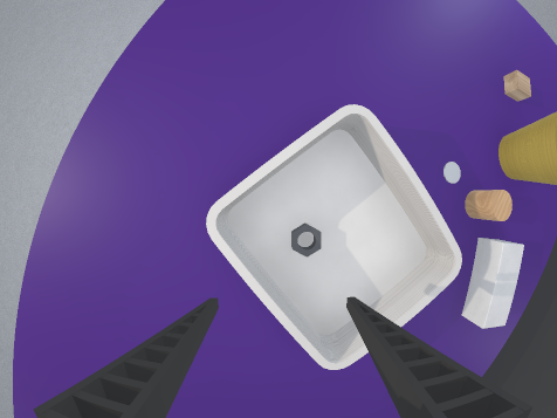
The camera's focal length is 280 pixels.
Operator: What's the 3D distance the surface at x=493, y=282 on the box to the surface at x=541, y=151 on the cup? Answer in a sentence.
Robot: The Euclidean distance from the surface at x=493, y=282 on the box to the surface at x=541, y=151 on the cup measures 145 millimetres.
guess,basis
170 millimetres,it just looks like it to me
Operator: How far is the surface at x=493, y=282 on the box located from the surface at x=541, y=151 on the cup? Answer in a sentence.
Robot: A string stretched from the surface at x=493, y=282 on the box to the surface at x=541, y=151 on the cup would measure 145 millimetres.
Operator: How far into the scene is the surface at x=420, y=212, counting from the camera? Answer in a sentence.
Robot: Seen from the camera, the surface at x=420, y=212 lies at a depth of 222 millimetres.
